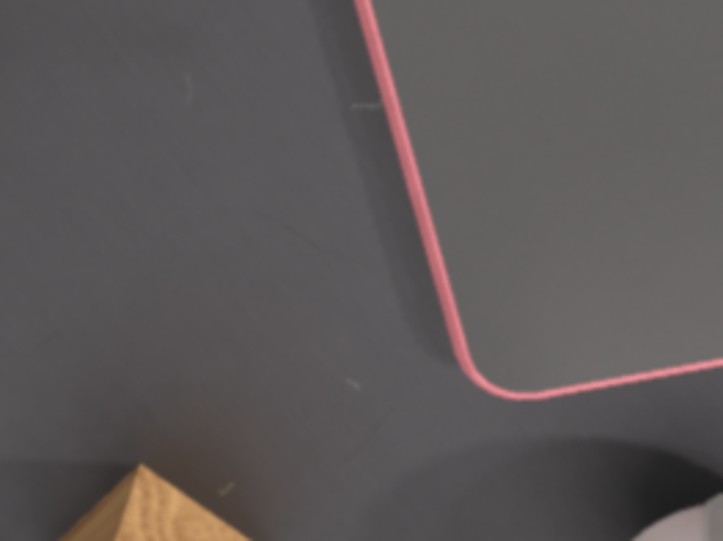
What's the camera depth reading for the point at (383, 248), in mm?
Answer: approx. 198 mm
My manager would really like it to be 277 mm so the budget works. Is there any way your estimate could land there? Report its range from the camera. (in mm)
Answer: approx. 198 mm
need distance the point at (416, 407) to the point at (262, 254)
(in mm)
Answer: approx. 34 mm
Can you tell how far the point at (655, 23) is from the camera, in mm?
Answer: approx. 169 mm
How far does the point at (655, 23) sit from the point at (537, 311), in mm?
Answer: approx. 45 mm
